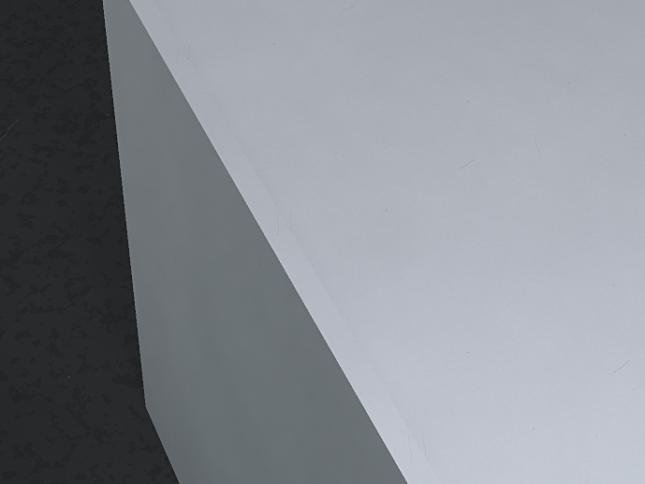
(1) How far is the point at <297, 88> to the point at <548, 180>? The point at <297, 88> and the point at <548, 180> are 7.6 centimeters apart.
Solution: 7.6 centimeters.
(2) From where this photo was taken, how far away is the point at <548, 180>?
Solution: 36 centimeters.
